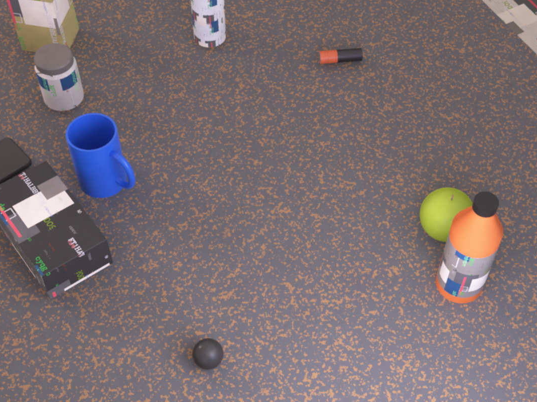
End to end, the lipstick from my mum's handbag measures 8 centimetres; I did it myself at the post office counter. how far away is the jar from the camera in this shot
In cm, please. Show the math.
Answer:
True size: about 10.4 cm
Edge pixels: (50, 44), (66, 110)
Apparent size = sqrt((66 - 50)^2 + (110 - 44)^2) = 68 px
Focal length: about 890 px
Depth = focal length * true size / apparent size = 890 * 10.4 / 68 = 136.1 cm
